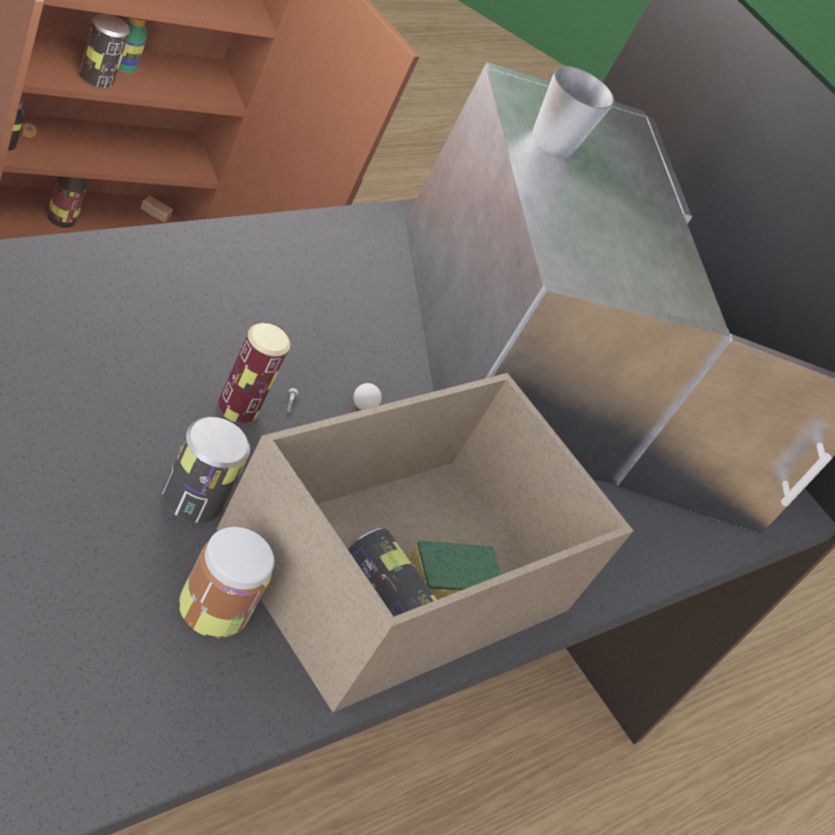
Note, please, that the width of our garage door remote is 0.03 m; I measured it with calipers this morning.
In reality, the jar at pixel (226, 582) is 0.08 m wide.
